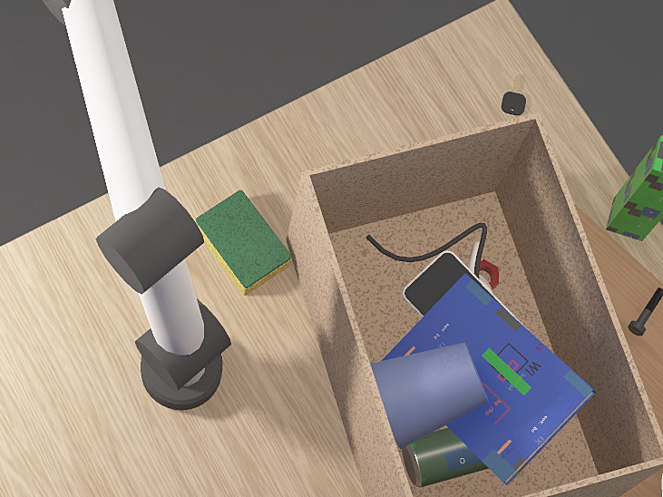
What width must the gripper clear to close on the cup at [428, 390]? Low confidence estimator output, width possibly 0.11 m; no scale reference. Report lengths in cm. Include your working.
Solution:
Distance ≈ 161.2 cm
Opposite edges: (383, 406), (478, 375)
Apparent span = √((478 − 383)² + (406 − 375)²) = 100 px
Focal length ≈ 1630 px
Actual span = distance × apparent span ÷ focal length = 161.2 × 100 ÷ 1630 = 9.9 cm
